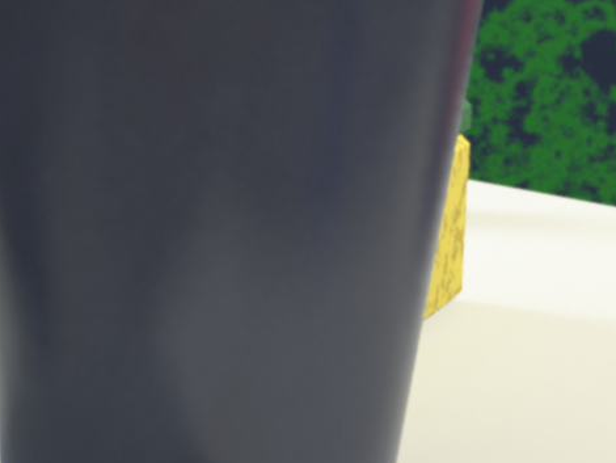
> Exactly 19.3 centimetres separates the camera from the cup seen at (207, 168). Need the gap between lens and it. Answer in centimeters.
19.3 centimetres
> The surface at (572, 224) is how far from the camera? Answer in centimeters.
About 40.2 centimetres
